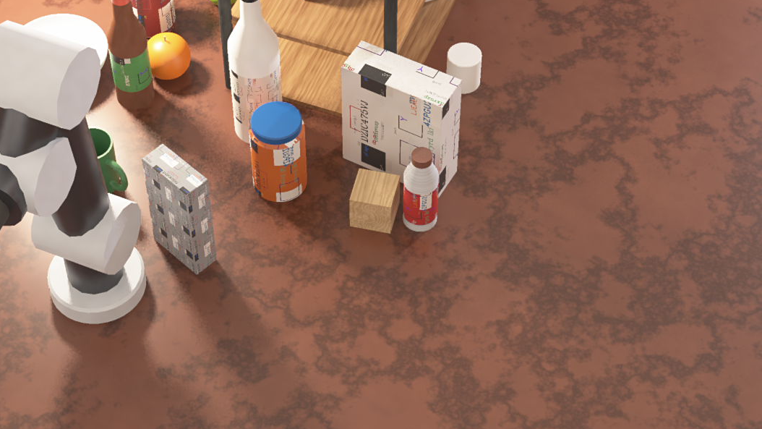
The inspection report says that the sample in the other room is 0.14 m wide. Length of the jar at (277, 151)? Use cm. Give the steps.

Distance from the camera ≈ 259.7 cm
Edges: (275, 101), (280, 201)
Apparent size = sqrt((280 - 275)^2 + (201 - 101)^2) = 100 px
Focal length ≈ 1760 px
Actual size = distance from the camera * apparent size / focal length = 259.7 * 100 / 1760 = 14.8 cm
